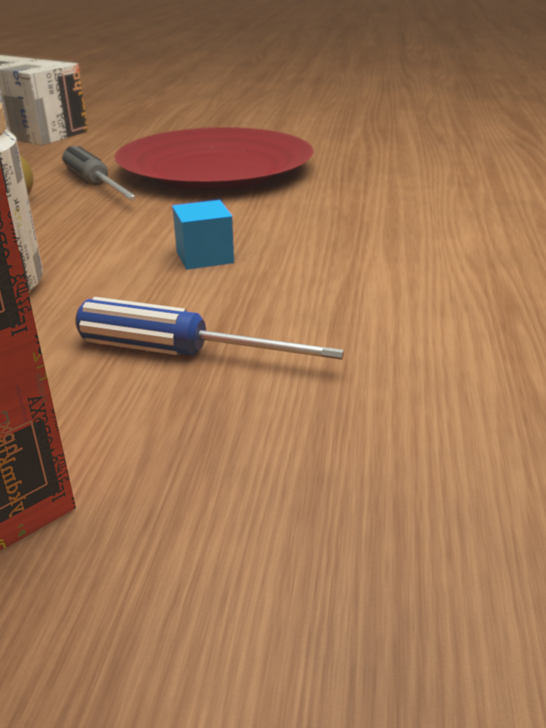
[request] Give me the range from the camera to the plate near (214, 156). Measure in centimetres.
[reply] 64.2 cm
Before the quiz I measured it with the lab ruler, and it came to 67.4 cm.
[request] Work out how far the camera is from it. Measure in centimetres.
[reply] 67.4 cm
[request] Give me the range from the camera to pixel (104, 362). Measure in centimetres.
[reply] 36 cm
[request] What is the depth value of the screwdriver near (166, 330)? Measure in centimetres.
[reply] 35.2 cm
